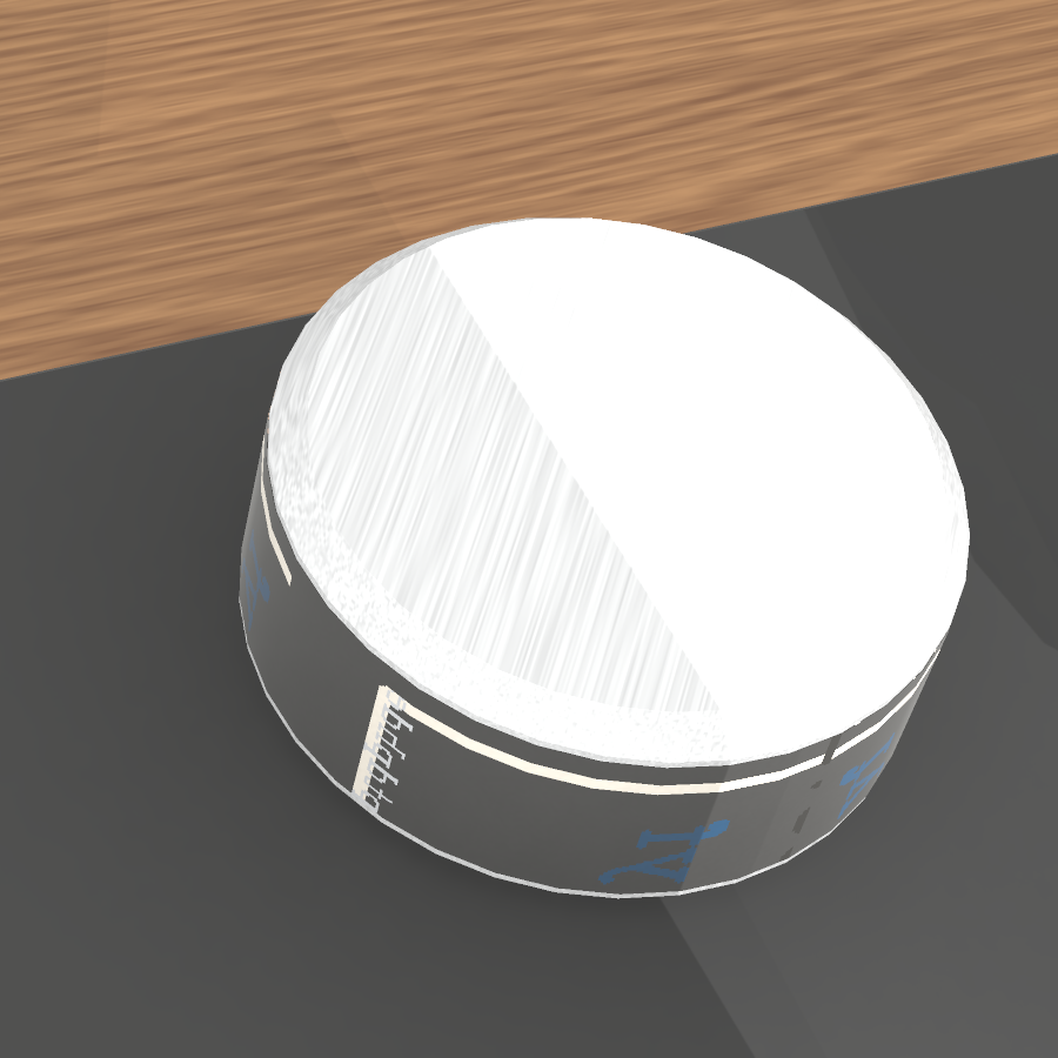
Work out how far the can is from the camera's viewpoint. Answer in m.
0.398 meters.

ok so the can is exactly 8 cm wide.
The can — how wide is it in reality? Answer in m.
0.08 meters.

